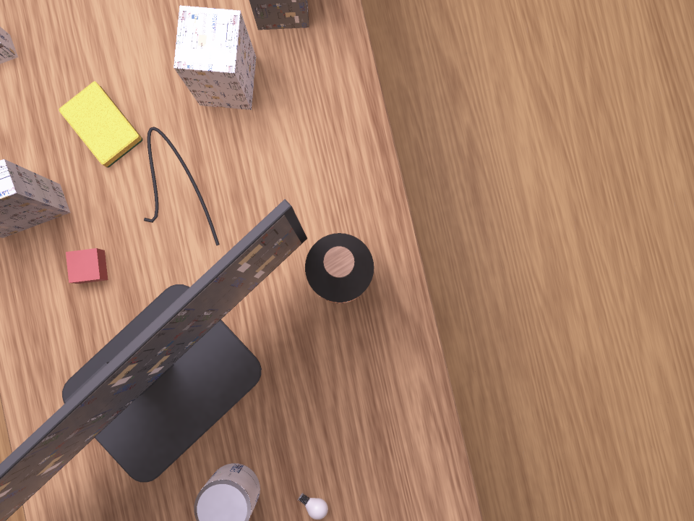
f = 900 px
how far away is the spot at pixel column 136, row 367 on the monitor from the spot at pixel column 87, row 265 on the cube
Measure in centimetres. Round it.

38 centimetres

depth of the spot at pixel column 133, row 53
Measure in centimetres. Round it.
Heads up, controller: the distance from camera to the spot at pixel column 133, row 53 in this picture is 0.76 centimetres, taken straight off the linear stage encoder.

0.76 centimetres can't be right. It looks like about 119 centimetres.

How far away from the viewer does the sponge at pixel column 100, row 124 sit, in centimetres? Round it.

116 centimetres

